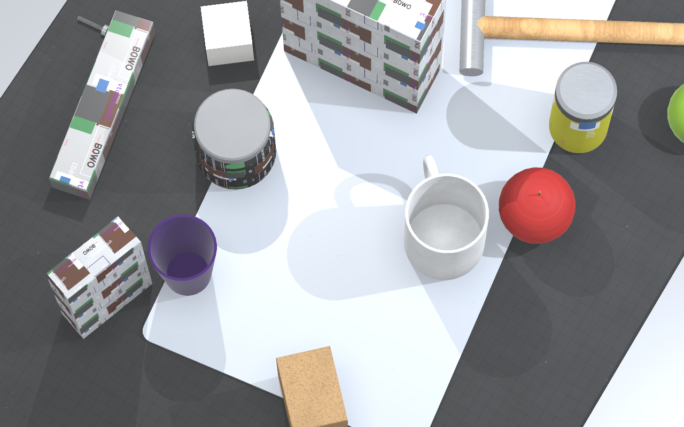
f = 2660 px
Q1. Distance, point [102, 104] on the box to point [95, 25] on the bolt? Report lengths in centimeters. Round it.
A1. 11 centimeters.

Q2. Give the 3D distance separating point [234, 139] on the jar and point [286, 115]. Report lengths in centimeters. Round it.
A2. 13 centimeters.

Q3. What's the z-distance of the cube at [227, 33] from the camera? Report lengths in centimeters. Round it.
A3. 297 centimeters.

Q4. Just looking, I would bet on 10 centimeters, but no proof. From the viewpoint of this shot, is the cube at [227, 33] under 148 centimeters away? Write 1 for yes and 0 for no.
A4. 0

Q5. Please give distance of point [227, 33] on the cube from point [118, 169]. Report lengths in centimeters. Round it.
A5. 19 centimeters.

